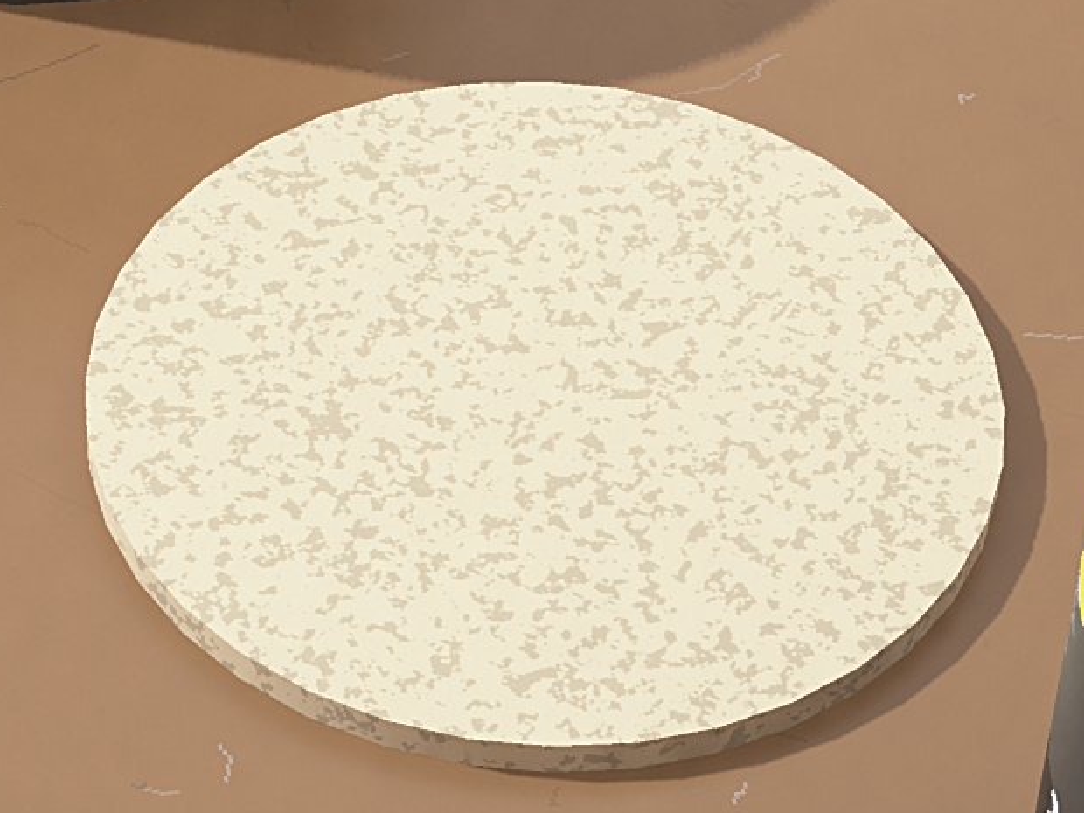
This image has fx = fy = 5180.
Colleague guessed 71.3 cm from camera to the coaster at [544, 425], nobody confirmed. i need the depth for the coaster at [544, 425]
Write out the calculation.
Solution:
Actual size ≈ 9.5 cm
Endpoints: (88, 427), (1002, 427)
Size in the image = 1002 - 88 = 914 px
Distance = focal length * actual size / size in the image = 5180 * 9.5 / 914 = 53.8 cm
